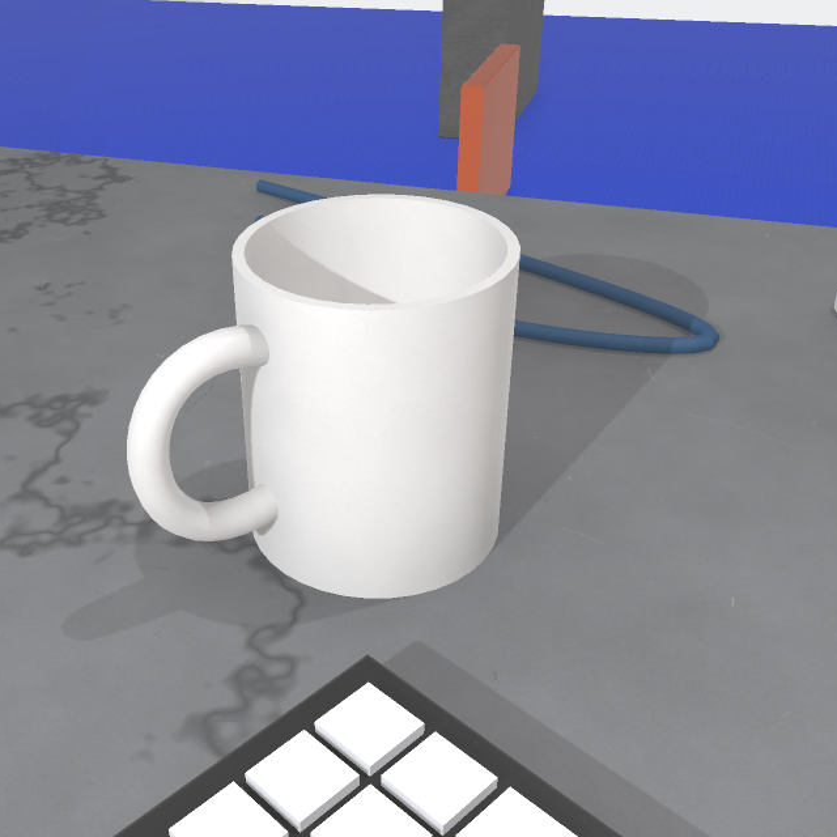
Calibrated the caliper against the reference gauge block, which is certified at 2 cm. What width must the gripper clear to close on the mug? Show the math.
Distance from the camera ≈ 25.8 cm
Edge pixels: (150, 378), (506, 406)
Size in pixels = √((506 − 150)² + (406 − 378)²) = 357 px
Focal length ≈ 1090 px
True size = distance from the camera × size in pixels ÷ focal length = 25.8 × 357 ÷ 1090 = 8.5 cm
